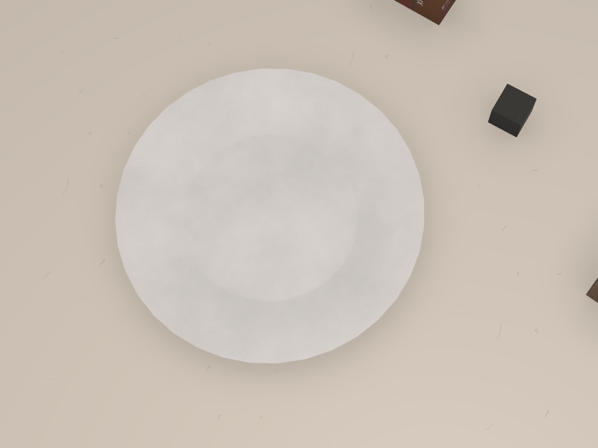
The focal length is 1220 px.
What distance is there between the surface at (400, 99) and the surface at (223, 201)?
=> Approx. 15.5 centimetres.
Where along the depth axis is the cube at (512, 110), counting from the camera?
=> Approx. 88.5 centimetres.
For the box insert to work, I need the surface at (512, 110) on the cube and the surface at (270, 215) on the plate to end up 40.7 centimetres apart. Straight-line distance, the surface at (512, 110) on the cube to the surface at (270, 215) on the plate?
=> Approx. 19.2 centimetres.
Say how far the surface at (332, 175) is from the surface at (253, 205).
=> Approx. 6.2 centimetres.
